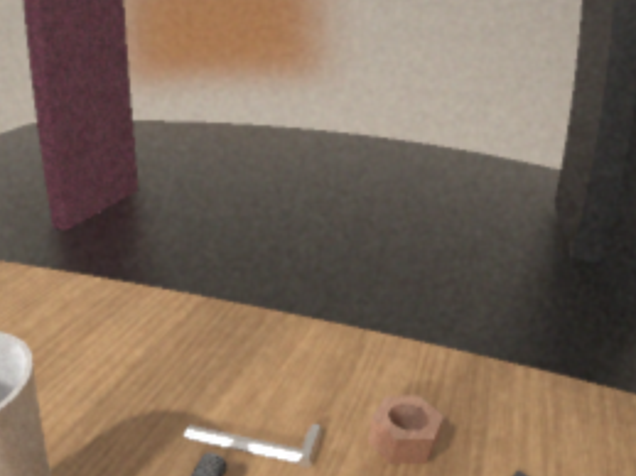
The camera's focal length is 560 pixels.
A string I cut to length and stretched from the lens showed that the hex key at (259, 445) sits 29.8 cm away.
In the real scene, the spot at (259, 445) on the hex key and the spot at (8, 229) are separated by 261.8 cm, point to point.
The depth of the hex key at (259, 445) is 29.8 cm.
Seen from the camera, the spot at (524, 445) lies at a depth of 32.3 cm.
